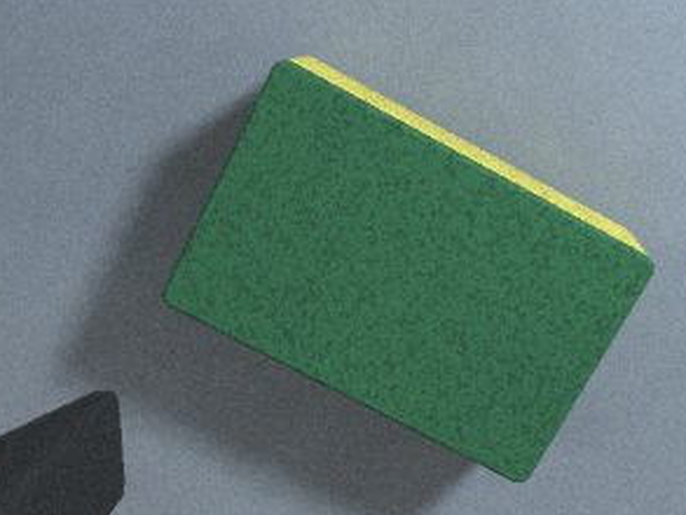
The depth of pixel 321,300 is 25 cm.
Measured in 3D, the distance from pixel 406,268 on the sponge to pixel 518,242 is 2.8 cm.
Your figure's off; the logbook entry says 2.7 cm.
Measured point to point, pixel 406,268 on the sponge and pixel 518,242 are 2.7 cm apart.
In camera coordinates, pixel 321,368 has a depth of 24.6 cm.
